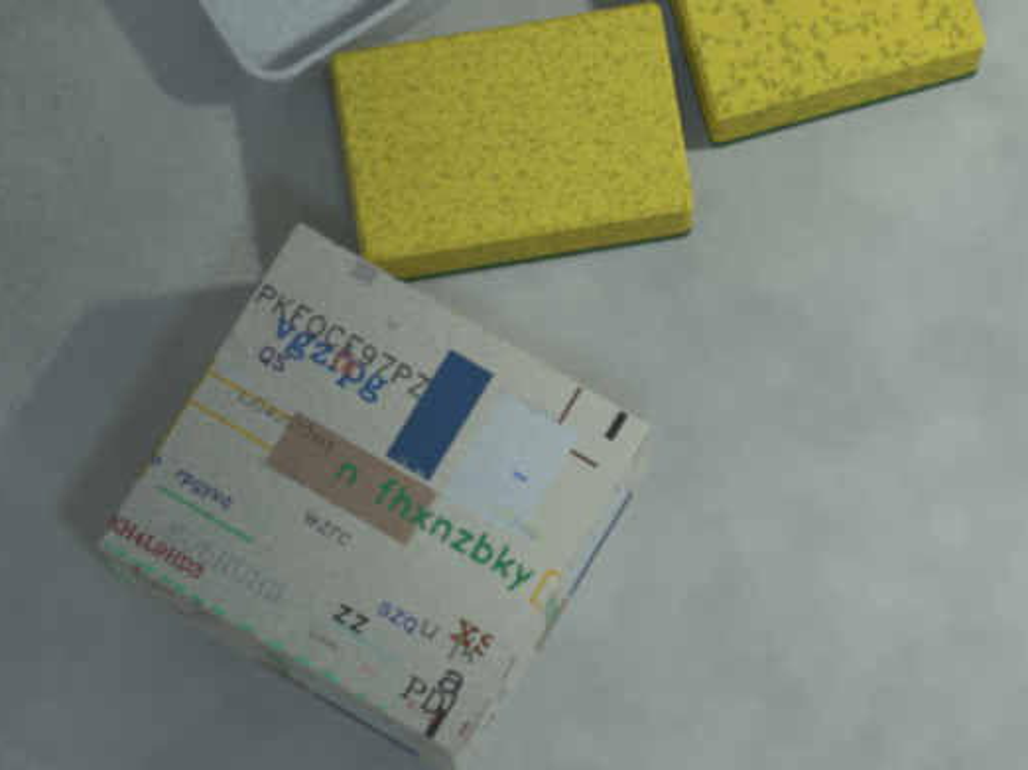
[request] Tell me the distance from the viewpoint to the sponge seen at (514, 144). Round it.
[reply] About 1.4m from the camera.
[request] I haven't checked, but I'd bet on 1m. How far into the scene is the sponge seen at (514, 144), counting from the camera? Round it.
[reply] 1.4m, roughly.
